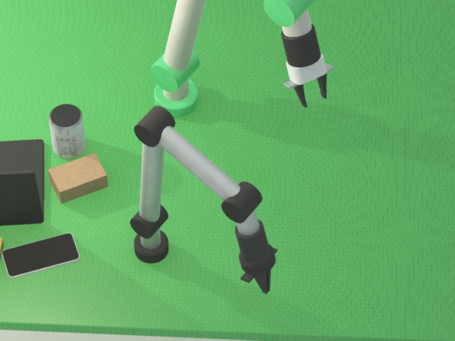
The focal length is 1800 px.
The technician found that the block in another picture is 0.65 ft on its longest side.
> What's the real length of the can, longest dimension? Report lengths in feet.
Approximately 0.4 ft.
